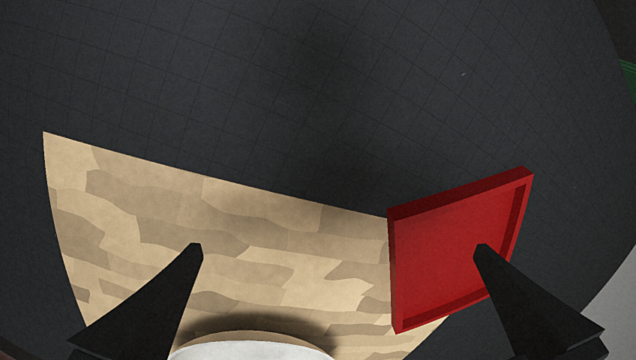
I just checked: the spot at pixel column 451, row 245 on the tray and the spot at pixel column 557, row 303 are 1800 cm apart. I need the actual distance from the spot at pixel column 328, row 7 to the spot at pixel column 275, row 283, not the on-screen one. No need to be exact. Approximately 16 cm.
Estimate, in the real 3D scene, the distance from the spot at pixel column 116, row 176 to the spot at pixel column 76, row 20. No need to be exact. Approximately 8 cm.
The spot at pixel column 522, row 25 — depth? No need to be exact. Approximately 11 cm.
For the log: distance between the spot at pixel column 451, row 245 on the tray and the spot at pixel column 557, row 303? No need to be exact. 1800 cm can't be right. It looks like about 14 cm.
